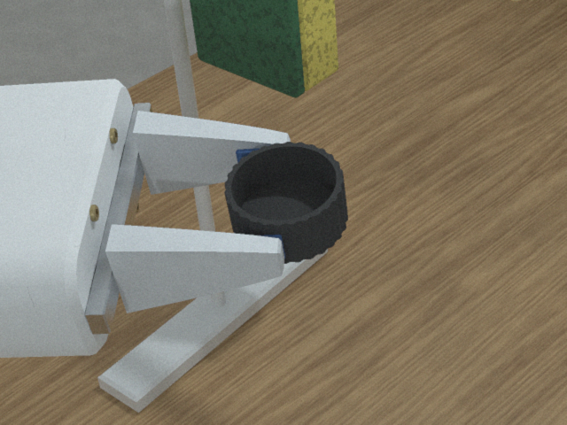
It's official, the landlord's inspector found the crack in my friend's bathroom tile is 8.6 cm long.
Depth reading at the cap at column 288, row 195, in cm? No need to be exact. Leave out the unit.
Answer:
35
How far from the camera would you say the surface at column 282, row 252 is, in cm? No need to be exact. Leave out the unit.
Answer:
33
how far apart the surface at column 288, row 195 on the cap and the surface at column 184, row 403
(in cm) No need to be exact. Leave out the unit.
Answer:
27
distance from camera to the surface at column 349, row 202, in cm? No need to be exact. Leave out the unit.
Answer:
72
